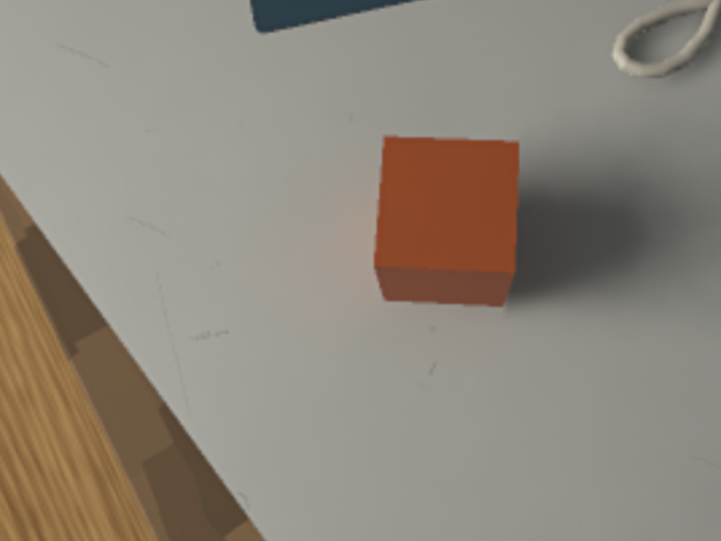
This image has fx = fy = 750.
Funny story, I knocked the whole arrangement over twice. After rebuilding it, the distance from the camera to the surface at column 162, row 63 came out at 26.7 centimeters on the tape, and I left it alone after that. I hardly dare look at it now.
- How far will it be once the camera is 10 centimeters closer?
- It works out to 16.7 centimeters.
